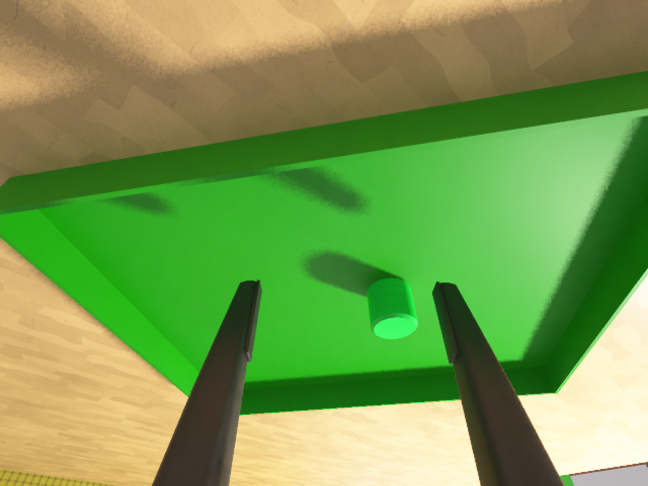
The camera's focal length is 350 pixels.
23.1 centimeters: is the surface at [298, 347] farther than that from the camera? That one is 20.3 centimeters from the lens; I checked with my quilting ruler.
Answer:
no
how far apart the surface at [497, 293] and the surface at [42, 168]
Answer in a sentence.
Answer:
As the crow flies, the surface at [497, 293] to the surface at [42, 168] is 18.8 centimeters.
